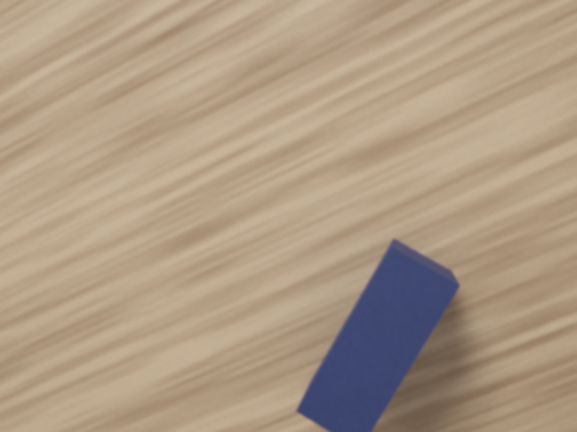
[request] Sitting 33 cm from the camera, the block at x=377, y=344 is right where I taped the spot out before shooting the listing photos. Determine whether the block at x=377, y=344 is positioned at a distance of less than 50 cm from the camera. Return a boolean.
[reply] true
